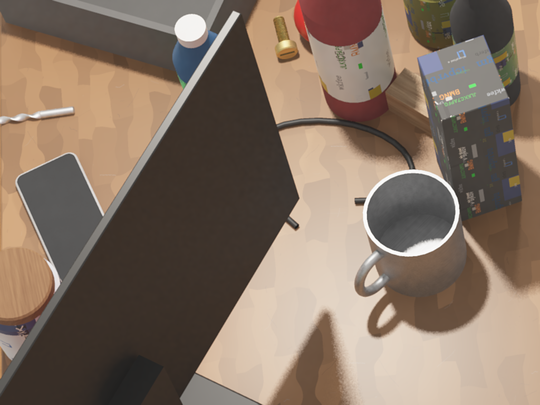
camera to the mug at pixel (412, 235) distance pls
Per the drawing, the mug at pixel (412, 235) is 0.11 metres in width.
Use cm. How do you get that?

Real size ~ 11.0 cm (given)
Opposite edges: (366, 233), (463, 234)
Apparent size = sqrt((463 - 366)**2 + (234 - 233)**2) = 97 px
Focal length ~ 2320 px
Depth = focal length * real size / apparent size = 2320 * 11.0 / 97 = 263.1 cm
